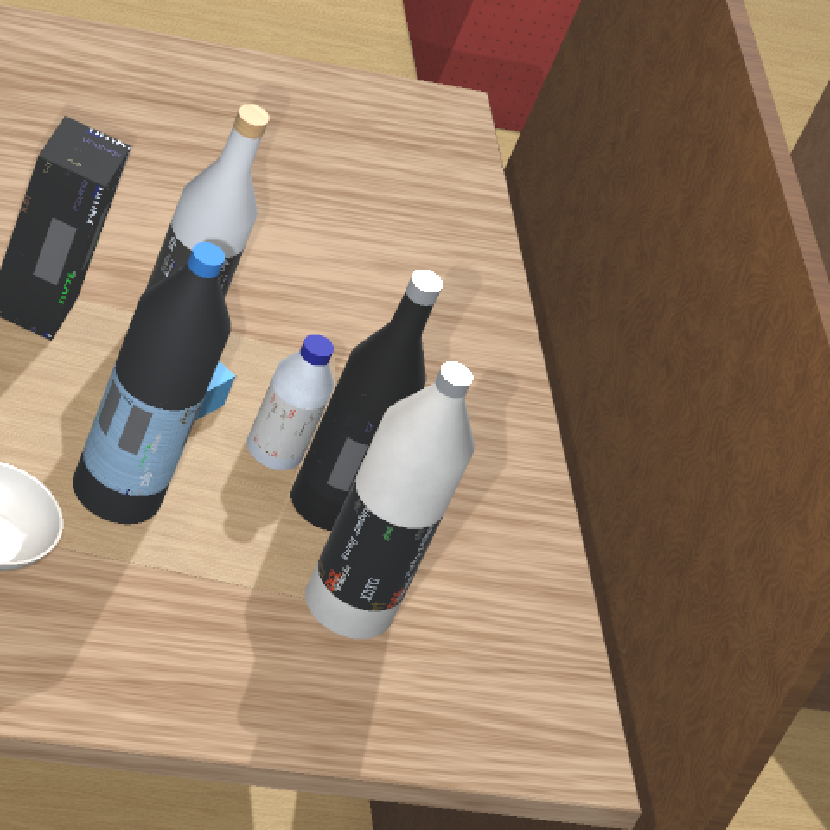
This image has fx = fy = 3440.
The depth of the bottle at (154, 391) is 10 feet.
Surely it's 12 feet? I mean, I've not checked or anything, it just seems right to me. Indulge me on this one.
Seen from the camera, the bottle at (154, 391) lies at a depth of 10 feet.
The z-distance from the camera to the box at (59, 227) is 11 feet.
